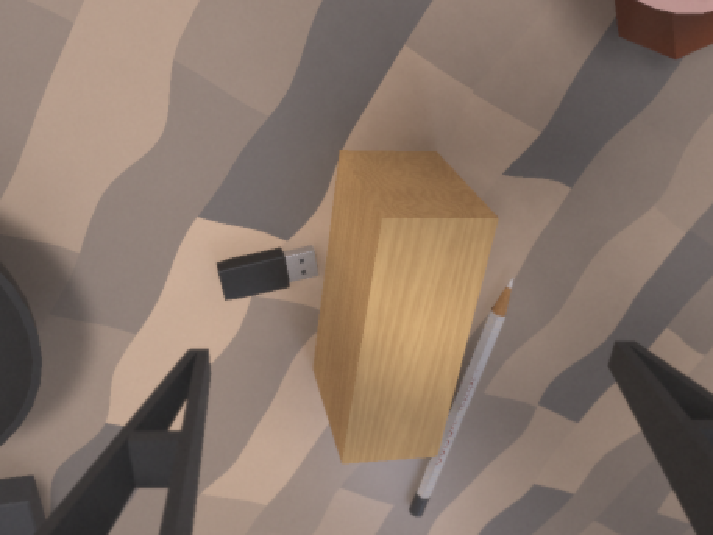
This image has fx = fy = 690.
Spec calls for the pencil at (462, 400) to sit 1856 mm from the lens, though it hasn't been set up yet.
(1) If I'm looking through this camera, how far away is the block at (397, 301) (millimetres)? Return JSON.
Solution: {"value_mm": 224}
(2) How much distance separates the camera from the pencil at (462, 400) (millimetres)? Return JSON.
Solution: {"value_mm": 325}
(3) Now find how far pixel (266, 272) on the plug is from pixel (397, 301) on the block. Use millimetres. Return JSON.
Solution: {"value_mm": 61}
